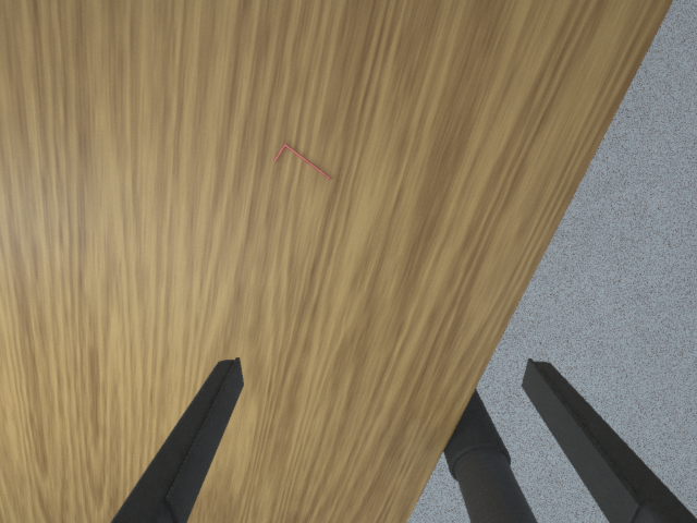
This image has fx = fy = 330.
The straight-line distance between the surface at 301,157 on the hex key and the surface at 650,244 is 1565 mm.
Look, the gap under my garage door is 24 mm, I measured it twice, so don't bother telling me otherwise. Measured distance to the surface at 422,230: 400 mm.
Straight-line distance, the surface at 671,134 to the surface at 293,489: 1720 mm.
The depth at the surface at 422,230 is 400 mm.
